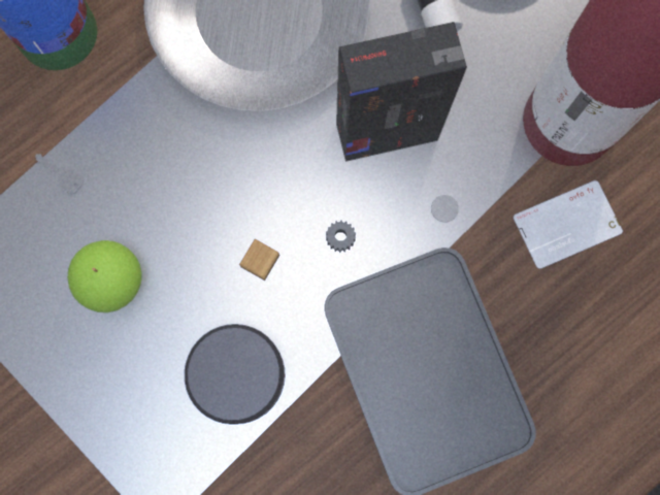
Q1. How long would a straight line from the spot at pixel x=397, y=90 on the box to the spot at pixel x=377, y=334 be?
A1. approx. 23.1 centimeters

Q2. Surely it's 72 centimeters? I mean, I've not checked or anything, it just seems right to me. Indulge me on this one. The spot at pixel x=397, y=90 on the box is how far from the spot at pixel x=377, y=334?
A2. approx. 23.1 centimeters

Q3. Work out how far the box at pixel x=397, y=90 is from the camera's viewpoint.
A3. approx. 67.5 centimeters

